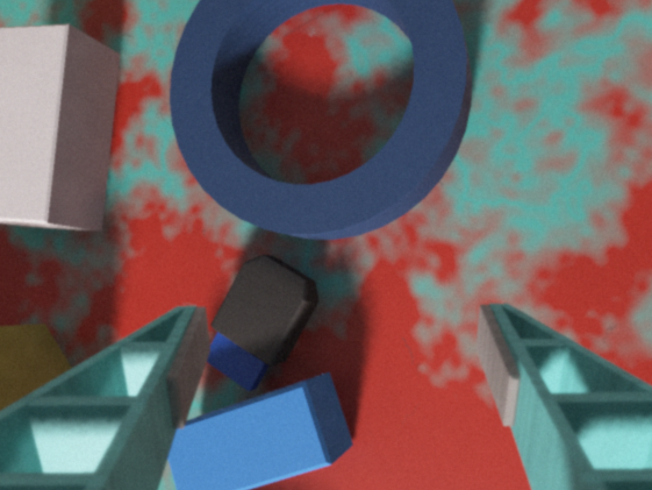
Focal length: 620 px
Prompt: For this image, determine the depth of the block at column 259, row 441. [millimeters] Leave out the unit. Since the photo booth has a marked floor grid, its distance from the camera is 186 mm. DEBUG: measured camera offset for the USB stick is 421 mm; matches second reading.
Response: 186

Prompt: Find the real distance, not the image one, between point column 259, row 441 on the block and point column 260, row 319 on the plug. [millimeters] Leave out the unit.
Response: 38

